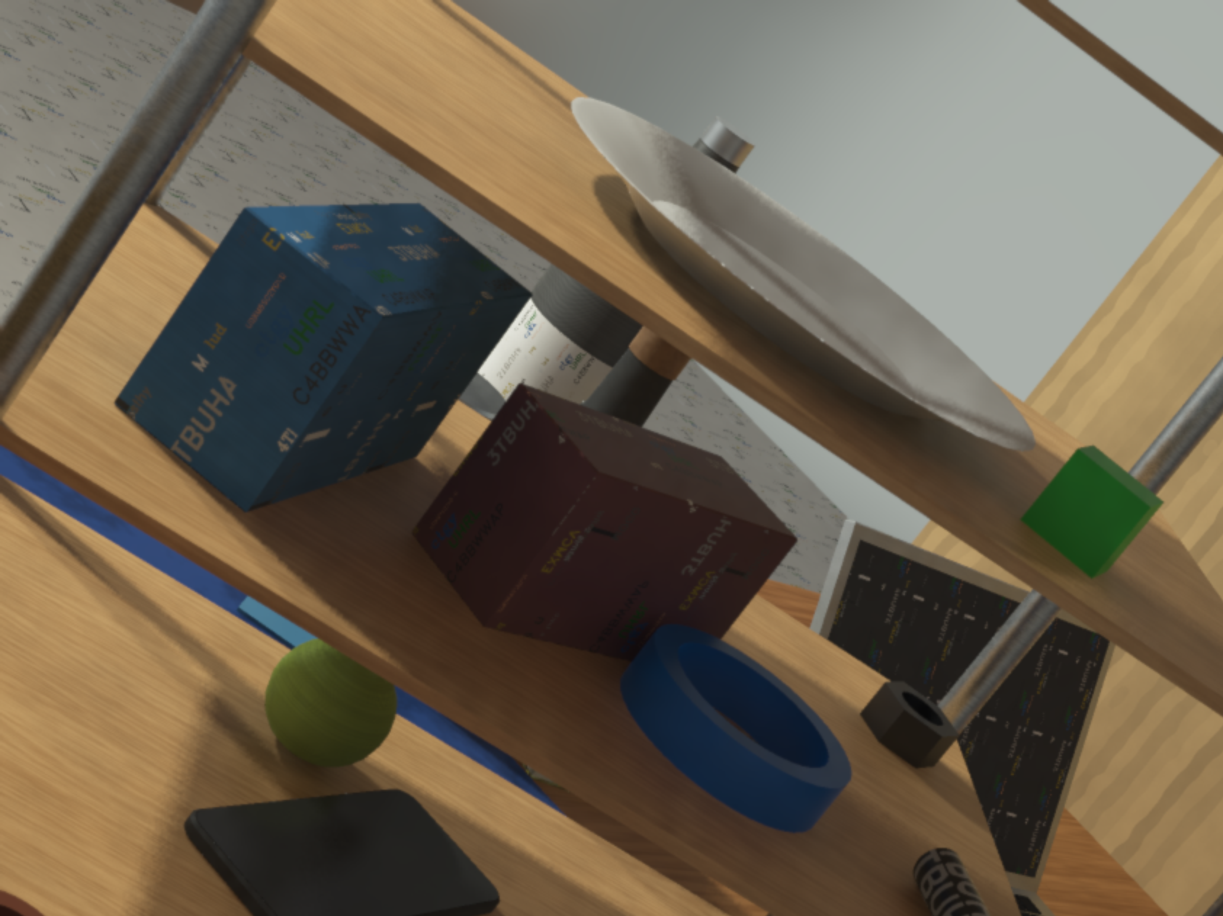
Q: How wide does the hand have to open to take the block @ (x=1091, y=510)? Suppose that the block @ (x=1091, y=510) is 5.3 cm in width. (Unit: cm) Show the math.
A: Physical size = 5.3 cm (from the question)
Answer: 5.3 cm
